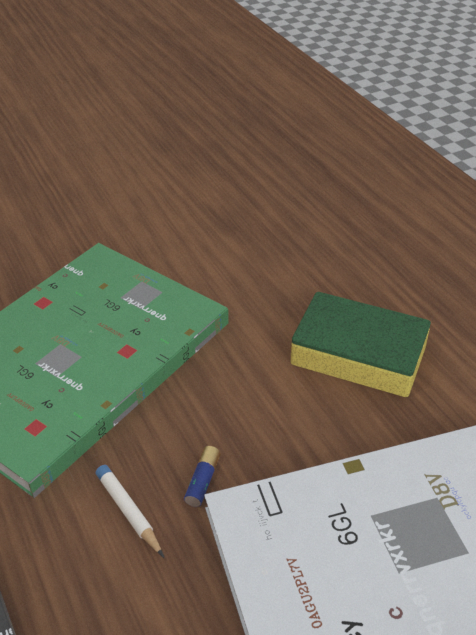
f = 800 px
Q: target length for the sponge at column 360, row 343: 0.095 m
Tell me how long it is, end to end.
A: 0.111 m
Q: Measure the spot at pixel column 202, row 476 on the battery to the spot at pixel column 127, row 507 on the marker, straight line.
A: 0.062 m
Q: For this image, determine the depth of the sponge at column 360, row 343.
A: 0.705 m
